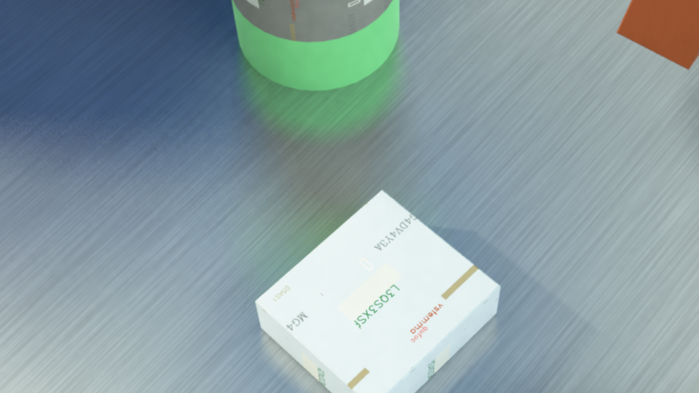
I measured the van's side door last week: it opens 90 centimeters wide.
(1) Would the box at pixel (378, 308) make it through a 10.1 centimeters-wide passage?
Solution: yes
